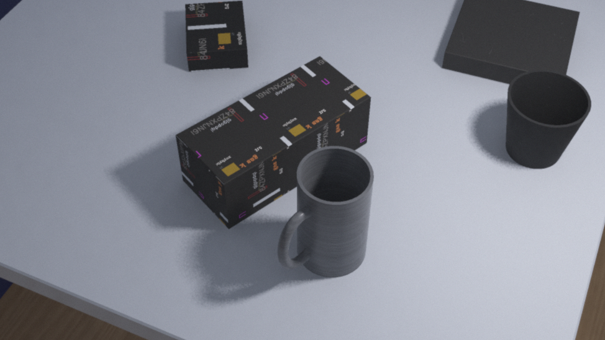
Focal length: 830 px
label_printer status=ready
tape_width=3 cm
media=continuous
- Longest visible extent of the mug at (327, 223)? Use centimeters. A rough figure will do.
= 13
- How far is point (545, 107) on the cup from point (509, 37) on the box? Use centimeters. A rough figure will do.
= 13
